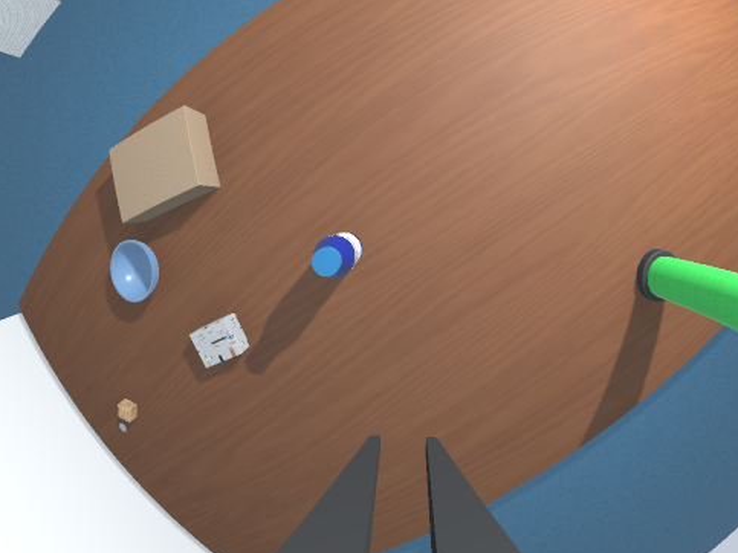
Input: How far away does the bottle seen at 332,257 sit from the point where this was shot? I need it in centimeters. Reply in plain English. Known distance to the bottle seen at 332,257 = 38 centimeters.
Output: Depth: 38 centimeters.
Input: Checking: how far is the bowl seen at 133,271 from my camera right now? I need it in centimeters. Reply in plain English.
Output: It's 55.6 centimeters away.
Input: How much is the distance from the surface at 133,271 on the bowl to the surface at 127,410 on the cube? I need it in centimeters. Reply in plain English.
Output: I get 27.5 centimeters.
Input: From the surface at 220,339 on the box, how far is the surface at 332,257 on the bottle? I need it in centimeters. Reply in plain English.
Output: 26.5 centimeters
